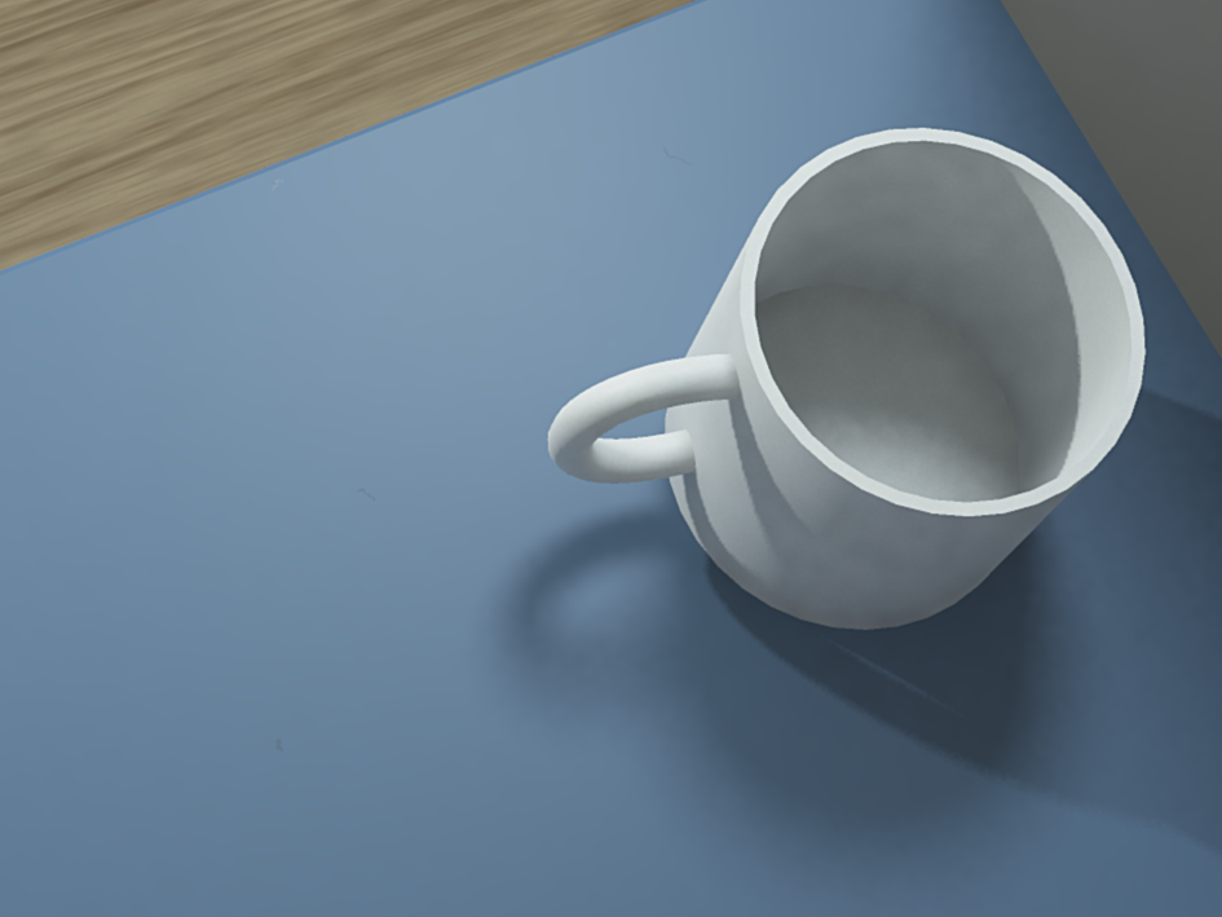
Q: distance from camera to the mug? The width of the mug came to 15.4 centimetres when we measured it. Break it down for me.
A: True span = 15.4 cm (your figure)
Edges: (710, 557), (1071, 192)
Apparent span = √((1071 - 710)² + (557 - 192)²) = 513 px
Focal length ≈ 2680 px
Depth = focal length · true span / apparent span = 2680 · 15.4 / 513 = 80.5 cm
